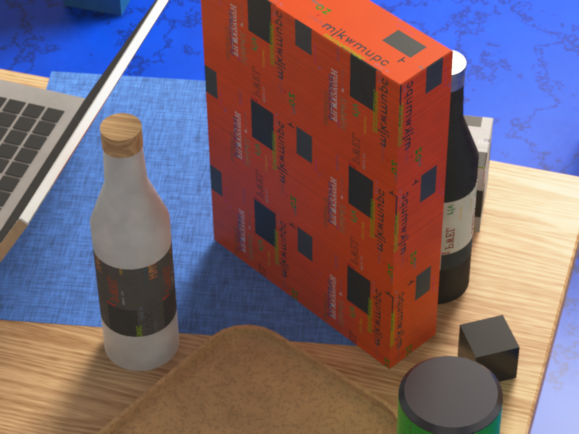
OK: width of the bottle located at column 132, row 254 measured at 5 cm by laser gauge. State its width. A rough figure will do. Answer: 5 cm
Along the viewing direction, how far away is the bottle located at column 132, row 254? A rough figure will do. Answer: 120 cm
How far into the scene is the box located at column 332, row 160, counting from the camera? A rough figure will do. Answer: 119 cm
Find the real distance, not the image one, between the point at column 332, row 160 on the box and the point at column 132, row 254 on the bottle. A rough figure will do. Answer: 14 cm
